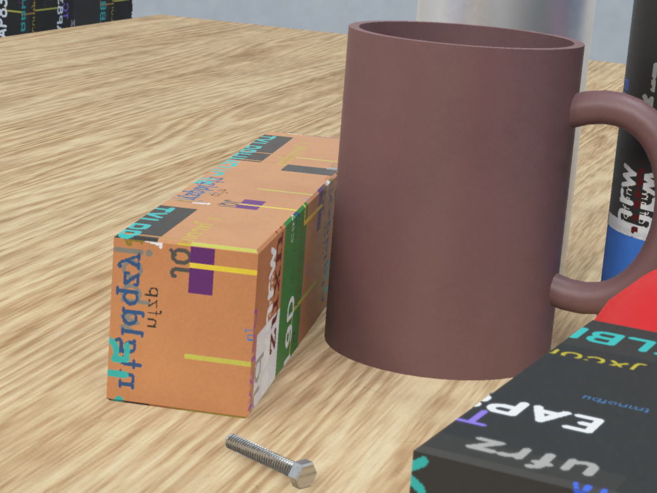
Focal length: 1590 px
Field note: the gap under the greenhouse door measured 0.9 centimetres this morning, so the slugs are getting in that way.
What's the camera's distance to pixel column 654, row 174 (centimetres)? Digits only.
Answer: 46.9
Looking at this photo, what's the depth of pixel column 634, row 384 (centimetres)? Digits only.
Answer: 26.9
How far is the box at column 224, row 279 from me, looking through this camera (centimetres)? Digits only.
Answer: 41.7
